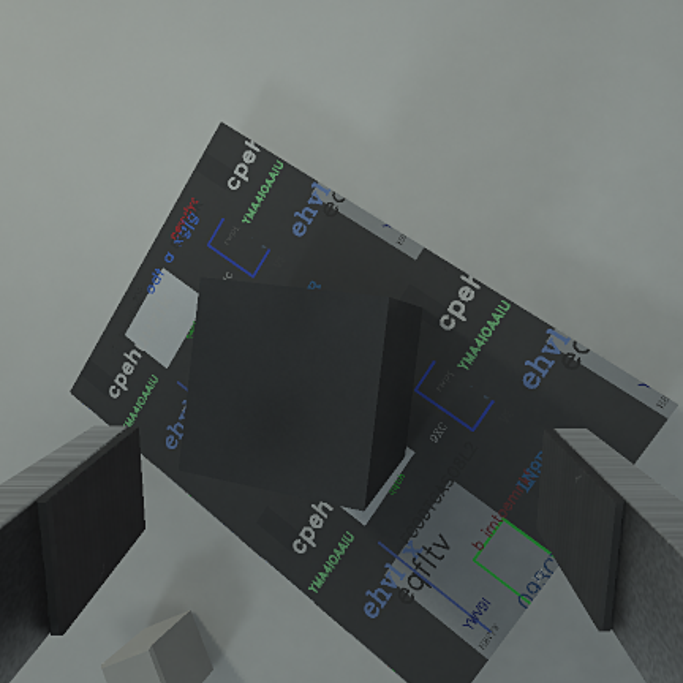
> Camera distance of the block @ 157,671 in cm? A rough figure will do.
19 centimetres
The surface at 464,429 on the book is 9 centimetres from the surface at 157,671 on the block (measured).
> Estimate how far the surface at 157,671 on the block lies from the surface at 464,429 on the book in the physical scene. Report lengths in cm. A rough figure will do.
9 centimetres
